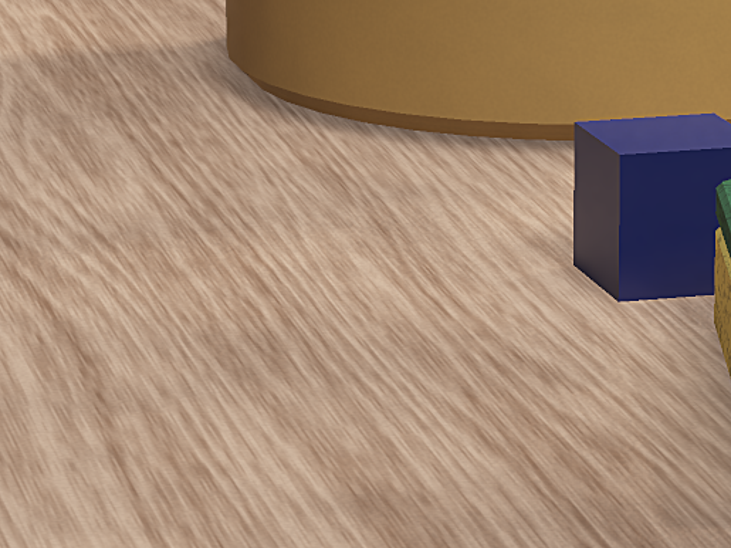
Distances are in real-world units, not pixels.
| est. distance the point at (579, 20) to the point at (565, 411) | 6.5 inches |
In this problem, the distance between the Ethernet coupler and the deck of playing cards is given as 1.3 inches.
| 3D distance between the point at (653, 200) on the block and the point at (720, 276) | 1.3 inches |
